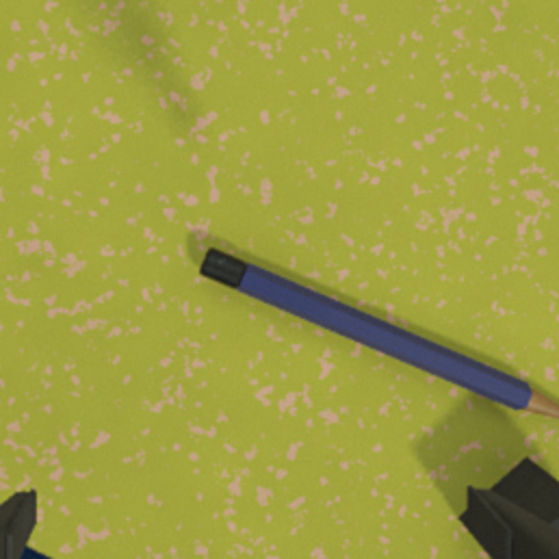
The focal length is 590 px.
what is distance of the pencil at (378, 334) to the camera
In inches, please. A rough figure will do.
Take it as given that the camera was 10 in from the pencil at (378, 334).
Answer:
10
